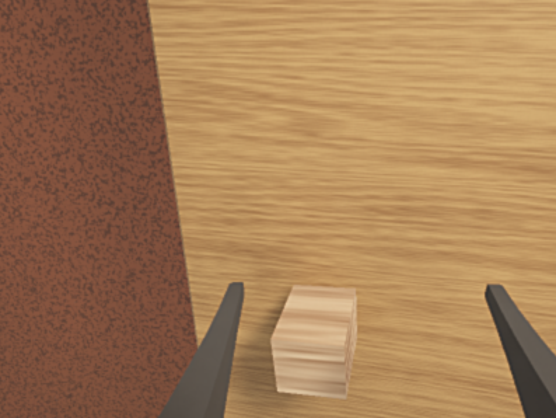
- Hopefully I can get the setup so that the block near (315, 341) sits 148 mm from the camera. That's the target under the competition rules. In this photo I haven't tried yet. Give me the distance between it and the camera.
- 169 mm
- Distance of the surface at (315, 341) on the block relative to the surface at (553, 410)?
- 101 mm
